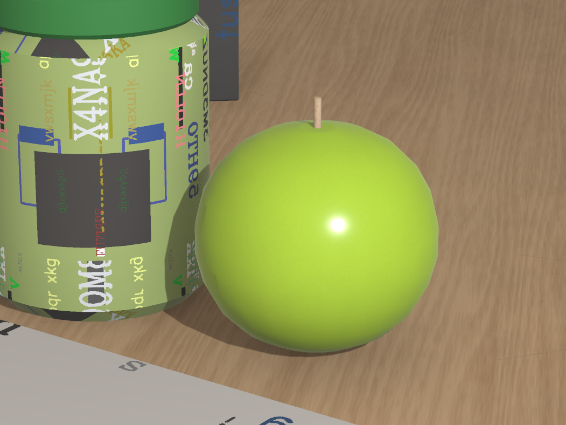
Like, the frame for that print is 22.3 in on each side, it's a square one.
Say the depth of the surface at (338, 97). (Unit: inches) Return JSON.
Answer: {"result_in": 38.1}
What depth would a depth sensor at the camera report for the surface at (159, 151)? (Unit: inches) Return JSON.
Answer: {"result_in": 26.5}
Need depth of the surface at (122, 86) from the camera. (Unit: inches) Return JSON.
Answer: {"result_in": 25.9}
